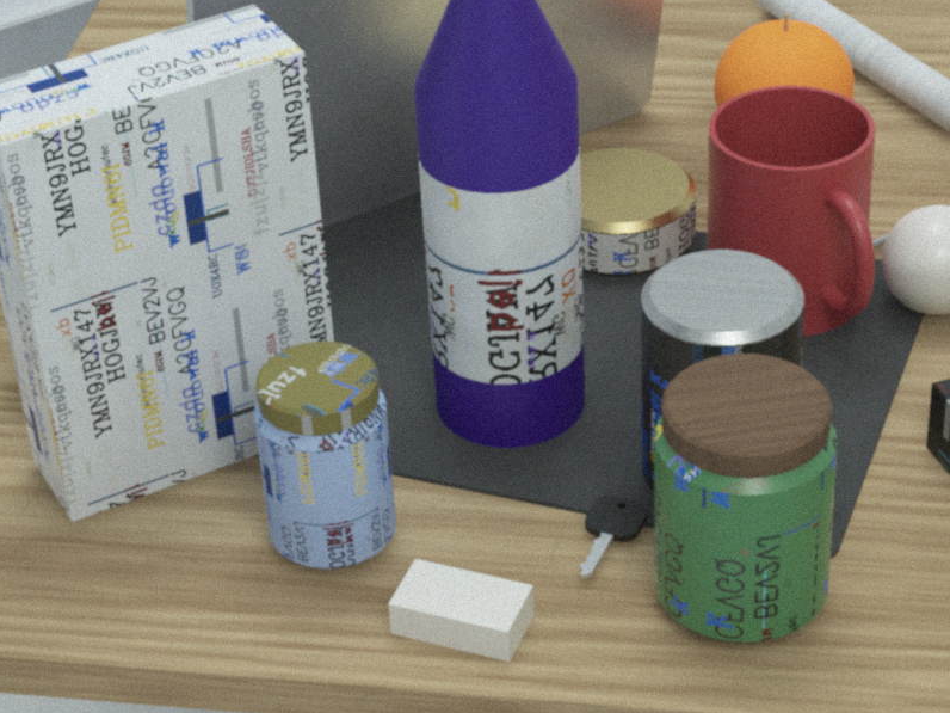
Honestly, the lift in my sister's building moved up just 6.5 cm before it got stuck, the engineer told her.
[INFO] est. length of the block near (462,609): 6.1 cm.
